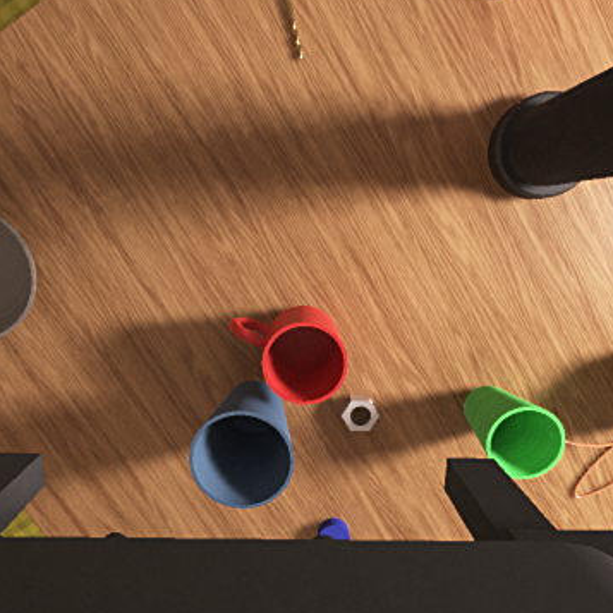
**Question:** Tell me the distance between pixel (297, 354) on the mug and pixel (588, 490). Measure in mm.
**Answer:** About 340 millimeters.

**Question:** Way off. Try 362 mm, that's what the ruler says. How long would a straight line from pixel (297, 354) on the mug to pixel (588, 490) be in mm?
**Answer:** 362 millimeters.

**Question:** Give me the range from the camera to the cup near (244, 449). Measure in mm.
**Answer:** About 464 millimeters.

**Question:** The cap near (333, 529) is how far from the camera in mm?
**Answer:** About 505 millimeters.

